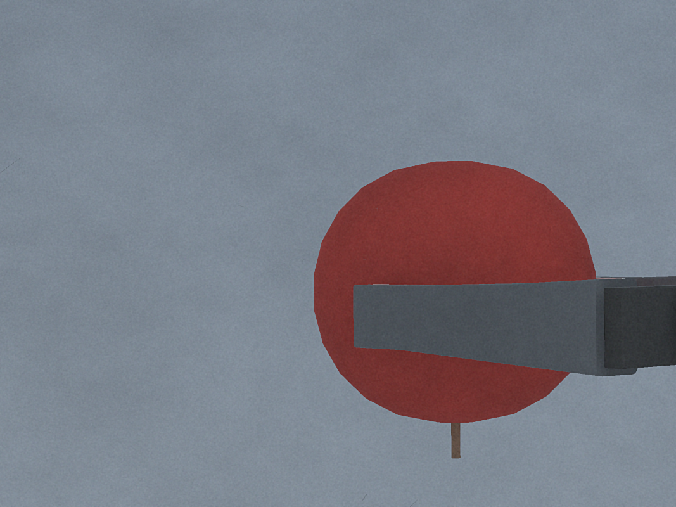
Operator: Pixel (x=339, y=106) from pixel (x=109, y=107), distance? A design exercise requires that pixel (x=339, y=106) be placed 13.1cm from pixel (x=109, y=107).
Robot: 10.2cm
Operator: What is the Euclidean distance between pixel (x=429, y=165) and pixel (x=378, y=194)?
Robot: 1.9cm
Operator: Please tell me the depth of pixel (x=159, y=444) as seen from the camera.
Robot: 103cm
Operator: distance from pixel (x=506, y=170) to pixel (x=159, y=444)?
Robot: 34.1cm
